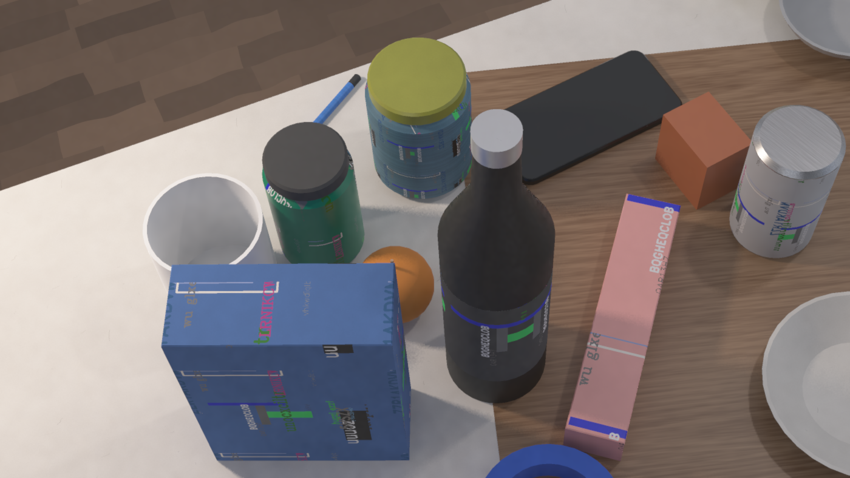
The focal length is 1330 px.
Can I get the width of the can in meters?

0.064 meters

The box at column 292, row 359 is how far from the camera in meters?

0.83 meters

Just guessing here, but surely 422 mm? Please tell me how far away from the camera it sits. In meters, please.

0.83 meters

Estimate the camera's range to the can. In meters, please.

0.952 meters

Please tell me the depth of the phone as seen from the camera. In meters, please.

1.118 meters

